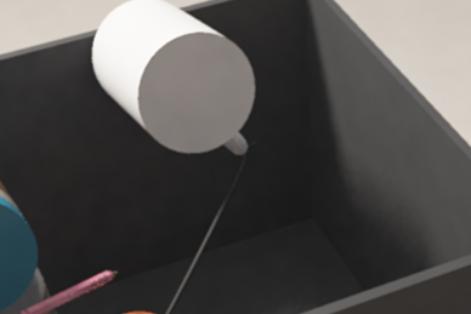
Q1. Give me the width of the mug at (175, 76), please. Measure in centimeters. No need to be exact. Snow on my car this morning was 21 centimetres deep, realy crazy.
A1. 7 centimetres.

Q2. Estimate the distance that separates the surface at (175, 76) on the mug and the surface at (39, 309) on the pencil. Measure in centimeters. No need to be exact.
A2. 16 centimetres.

